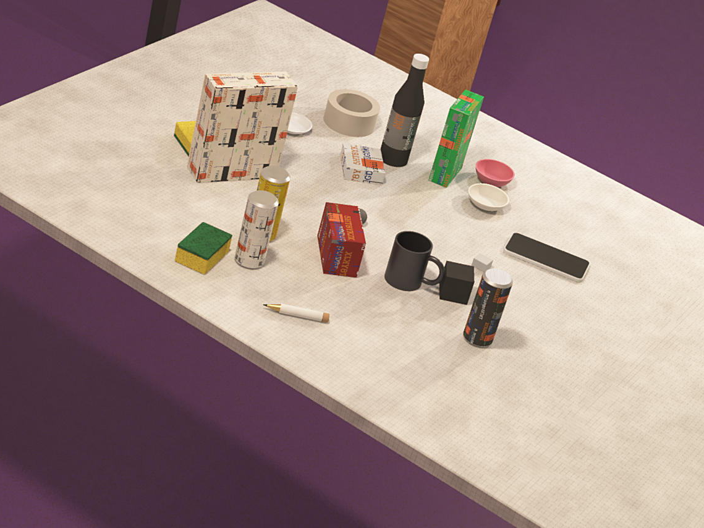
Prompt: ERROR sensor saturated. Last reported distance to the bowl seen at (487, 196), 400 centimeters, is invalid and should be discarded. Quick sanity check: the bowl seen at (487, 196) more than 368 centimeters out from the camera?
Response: no

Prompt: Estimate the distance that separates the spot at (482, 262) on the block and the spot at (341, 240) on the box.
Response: 30 centimeters

